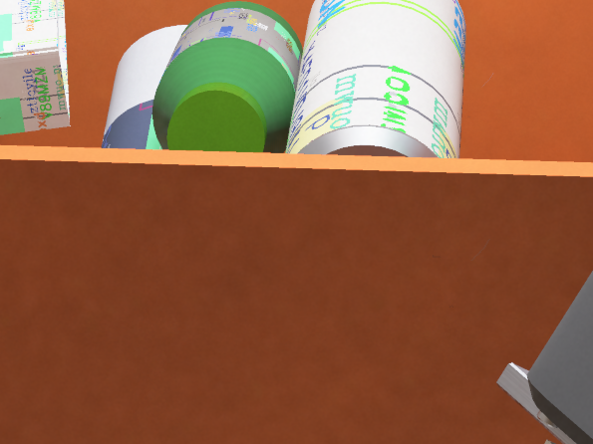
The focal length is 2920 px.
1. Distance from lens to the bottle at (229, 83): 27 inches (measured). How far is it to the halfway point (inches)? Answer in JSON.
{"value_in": 13.5}
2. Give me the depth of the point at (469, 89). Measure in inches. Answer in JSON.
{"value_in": 33.3}
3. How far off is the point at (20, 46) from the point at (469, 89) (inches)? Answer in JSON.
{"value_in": 9.1}
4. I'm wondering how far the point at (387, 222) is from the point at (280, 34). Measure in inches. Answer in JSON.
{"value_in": 8.2}
